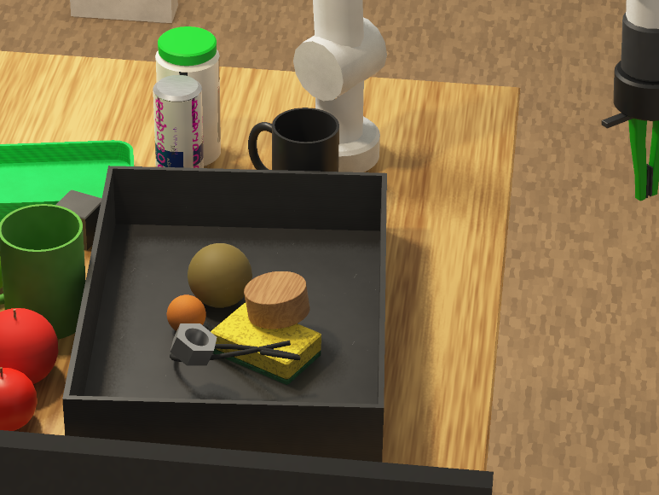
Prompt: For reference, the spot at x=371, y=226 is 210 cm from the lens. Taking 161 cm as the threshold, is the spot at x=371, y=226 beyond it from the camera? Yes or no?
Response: Yes.

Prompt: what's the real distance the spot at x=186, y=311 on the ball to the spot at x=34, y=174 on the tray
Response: 30 cm.

